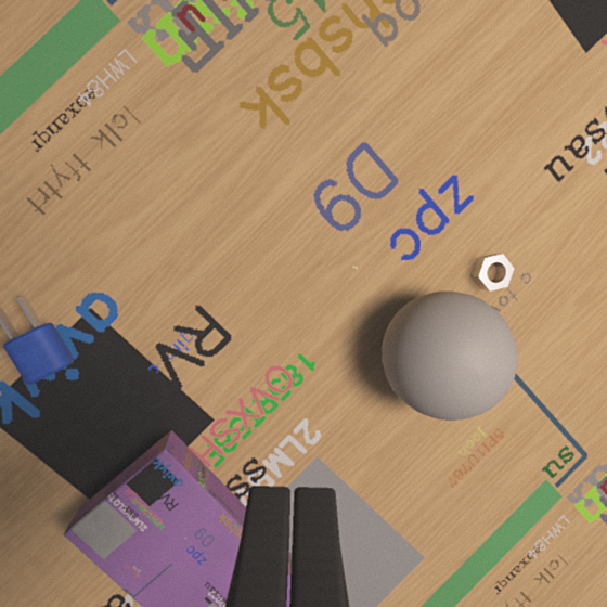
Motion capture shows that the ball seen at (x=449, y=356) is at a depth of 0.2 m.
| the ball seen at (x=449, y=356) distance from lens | 0.2 m |
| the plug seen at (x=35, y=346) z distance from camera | 0.217 m |
